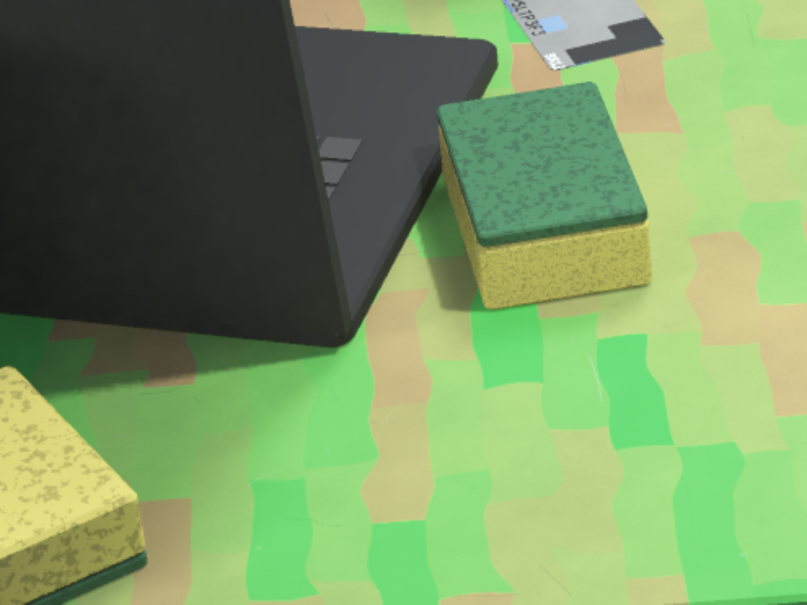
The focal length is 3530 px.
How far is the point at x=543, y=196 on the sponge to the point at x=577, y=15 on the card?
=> Roughly 0.21 metres.
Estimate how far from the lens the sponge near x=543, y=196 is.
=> 1.4 metres.
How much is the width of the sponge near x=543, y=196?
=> About 0.08 metres across.
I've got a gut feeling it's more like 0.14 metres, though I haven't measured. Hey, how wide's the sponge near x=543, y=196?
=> I'd say 0.08 metres.
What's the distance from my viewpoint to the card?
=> It's about 1.59 metres away.
